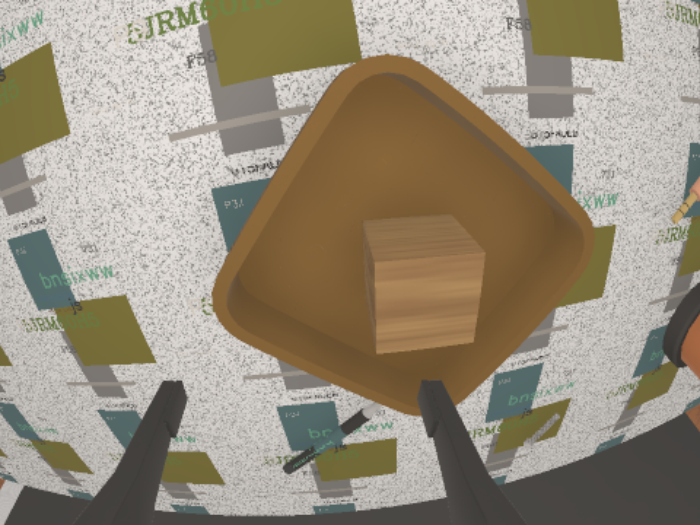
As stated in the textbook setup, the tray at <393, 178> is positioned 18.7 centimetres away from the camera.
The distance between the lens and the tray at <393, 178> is 18.7 centimetres.
